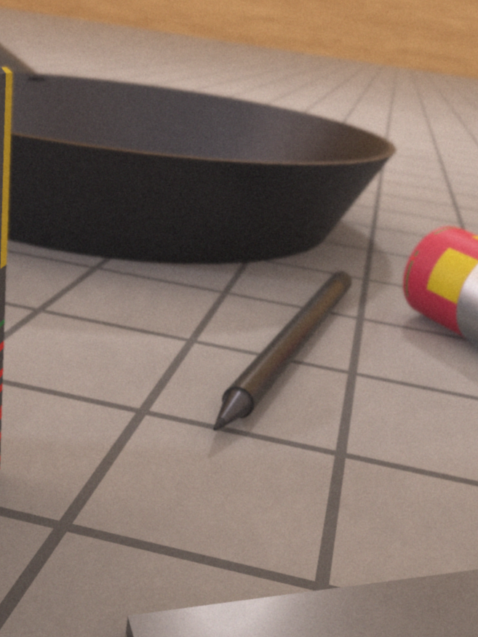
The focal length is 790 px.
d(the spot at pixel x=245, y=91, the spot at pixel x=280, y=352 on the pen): 89.1 cm
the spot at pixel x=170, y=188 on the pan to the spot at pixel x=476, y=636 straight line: 18.5 cm
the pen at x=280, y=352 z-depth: 21.5 cm
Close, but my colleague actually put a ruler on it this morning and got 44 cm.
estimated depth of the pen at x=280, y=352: 44 cm
